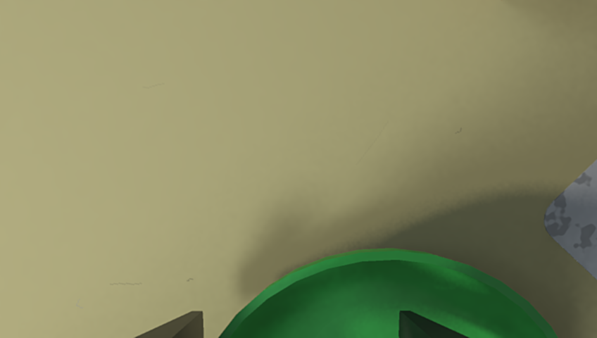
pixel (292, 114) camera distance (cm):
16.9
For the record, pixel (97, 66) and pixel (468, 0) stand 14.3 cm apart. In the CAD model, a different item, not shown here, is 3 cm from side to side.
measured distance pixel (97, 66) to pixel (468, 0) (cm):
14.3
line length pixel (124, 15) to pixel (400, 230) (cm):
13.7
